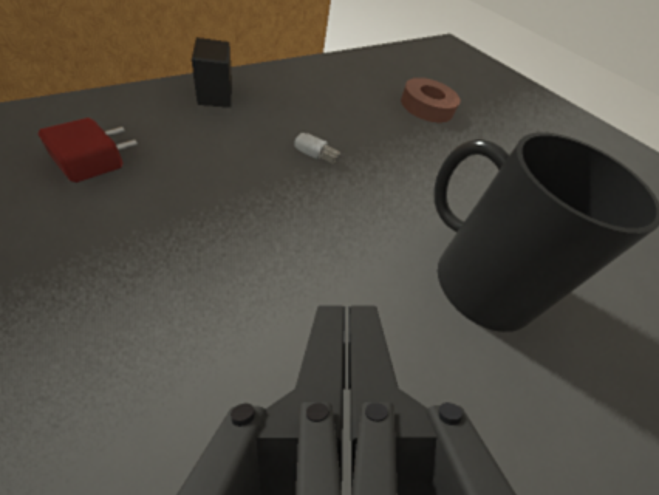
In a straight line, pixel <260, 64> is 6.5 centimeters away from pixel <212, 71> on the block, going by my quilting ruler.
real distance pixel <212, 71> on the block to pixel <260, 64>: 6.5 centimeters
